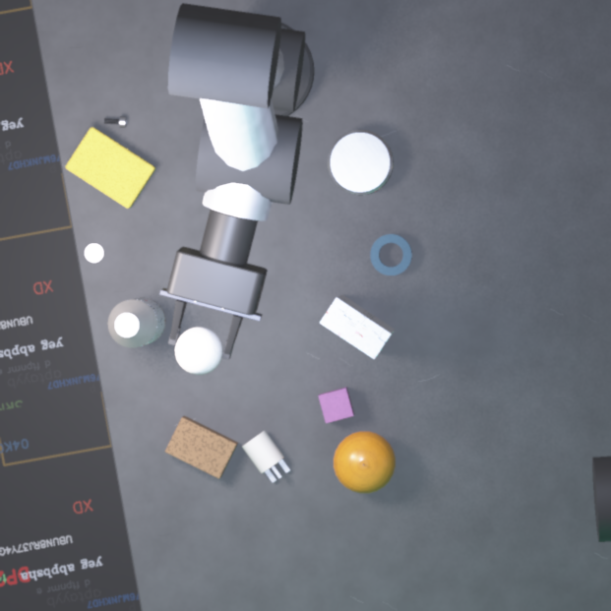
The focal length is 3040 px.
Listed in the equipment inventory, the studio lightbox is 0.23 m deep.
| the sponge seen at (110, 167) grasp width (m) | 0.07 |
